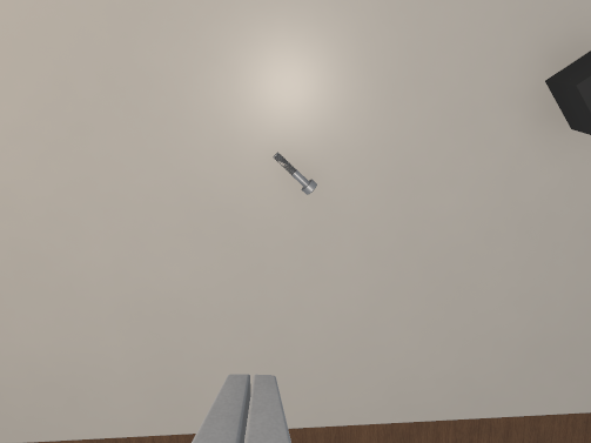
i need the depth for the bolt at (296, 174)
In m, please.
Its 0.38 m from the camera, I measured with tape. 0.38 m
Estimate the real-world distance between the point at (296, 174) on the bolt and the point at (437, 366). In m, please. 0.21 m
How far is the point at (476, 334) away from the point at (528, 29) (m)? 0.241 m
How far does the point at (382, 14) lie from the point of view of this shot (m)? 0.353 m
